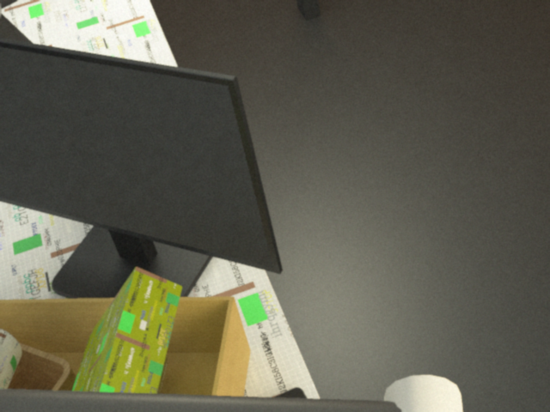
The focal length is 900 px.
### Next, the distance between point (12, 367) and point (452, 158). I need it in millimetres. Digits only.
1517

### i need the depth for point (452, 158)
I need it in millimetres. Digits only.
2375

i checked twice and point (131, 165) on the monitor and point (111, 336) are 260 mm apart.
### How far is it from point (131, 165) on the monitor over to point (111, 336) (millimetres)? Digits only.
260

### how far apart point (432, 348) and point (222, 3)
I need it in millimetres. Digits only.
1580

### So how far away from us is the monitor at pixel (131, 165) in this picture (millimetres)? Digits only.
1168

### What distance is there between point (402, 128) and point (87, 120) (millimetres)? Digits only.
1458

